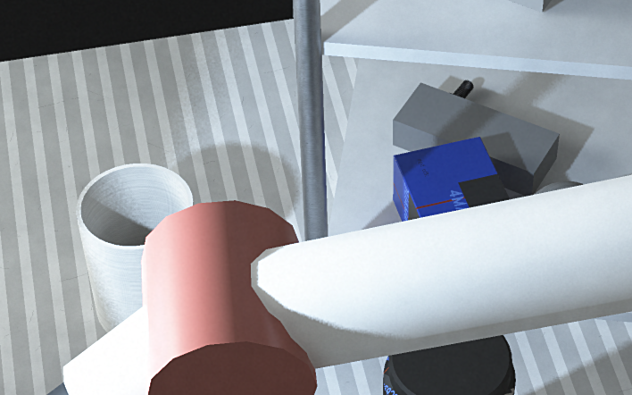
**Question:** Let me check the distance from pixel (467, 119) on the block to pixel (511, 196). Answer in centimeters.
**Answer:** 7 cm

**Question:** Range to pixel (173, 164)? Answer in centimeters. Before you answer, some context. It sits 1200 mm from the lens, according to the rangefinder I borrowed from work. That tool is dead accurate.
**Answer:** 120 cm

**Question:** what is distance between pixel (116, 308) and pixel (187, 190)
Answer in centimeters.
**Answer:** 9.1 cm

